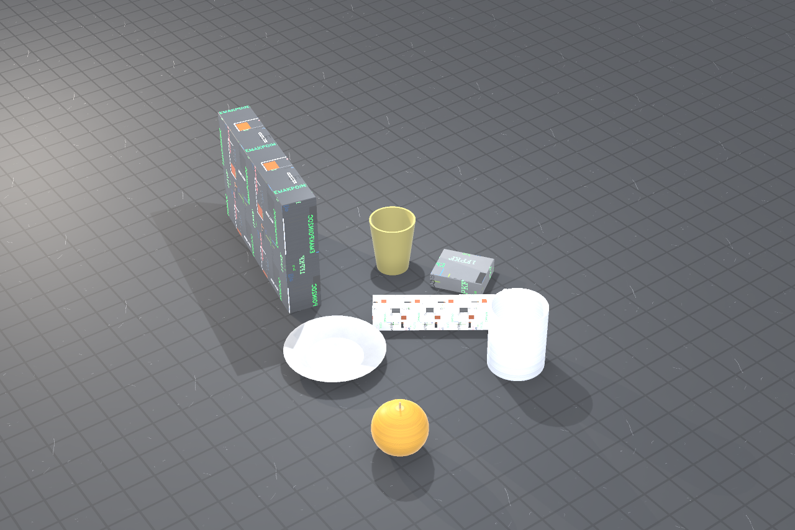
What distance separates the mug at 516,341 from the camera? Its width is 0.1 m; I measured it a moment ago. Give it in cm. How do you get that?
Physical size ≈ 10.0 cm (from the question)
Opposite edges: (488, 332), (546, 336)
Size in the image = √((546 − 488)² + (336 − 332)²) = 58 px
Focal length ≈ 1320 px
Depth = focal length × physical size / size in the image = 1320 × 10.0 / 58 = 227.6 cm
